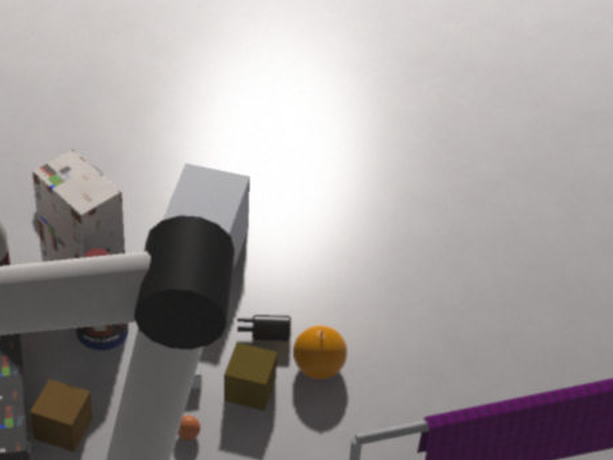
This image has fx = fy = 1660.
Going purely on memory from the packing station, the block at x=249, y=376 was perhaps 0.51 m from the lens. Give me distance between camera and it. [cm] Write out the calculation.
Physical span ≈ 5.7 cm
Edge pixels: (225, 370), (273, 381)
Apparent span = sqrt((273 - 225)^2 + (381 - 370)^2) = 49 px
Distance from the camera = focal length * physical span / apparent span = 1660 * 5.7 / 49 = 193.1 cm
